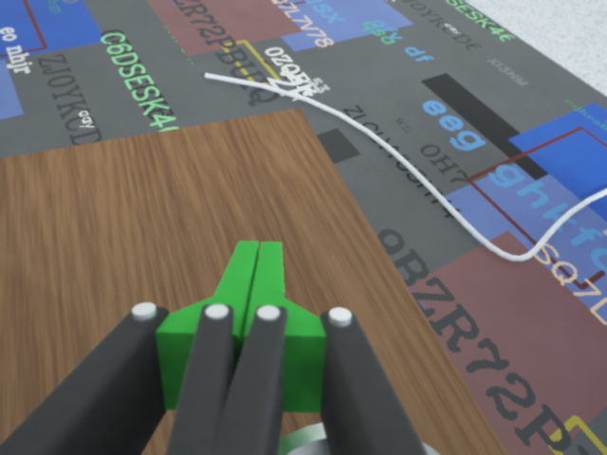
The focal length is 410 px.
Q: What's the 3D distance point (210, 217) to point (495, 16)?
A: 2798 millimetres
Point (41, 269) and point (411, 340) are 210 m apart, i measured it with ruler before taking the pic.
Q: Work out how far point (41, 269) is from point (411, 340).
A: About 213 millimetres, going by the photo. Is 210 m a typo?
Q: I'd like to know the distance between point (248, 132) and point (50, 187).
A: 140 millimetres
